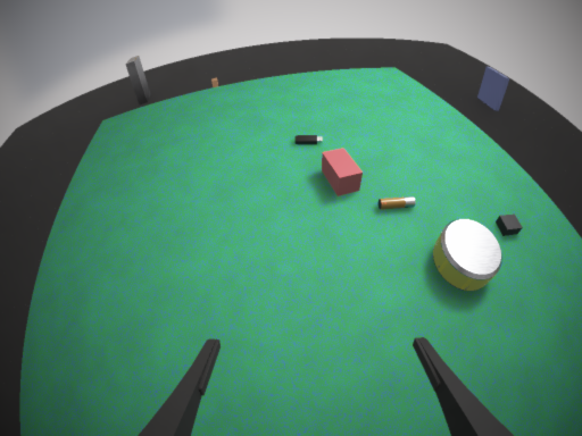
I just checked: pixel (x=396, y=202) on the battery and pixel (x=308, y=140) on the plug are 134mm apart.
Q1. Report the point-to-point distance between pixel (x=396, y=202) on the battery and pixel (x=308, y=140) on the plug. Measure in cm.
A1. 13.4 cm

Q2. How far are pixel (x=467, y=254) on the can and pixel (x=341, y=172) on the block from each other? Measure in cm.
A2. 13.6 cm

